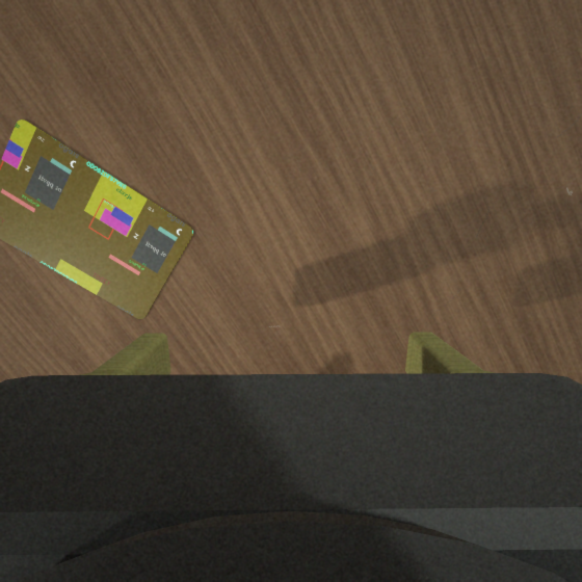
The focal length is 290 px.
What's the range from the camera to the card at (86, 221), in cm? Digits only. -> 13.6
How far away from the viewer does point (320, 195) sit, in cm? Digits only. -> 13.5
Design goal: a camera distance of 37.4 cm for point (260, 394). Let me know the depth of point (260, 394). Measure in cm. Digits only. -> 3.9
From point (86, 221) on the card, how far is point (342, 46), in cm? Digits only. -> 13.6
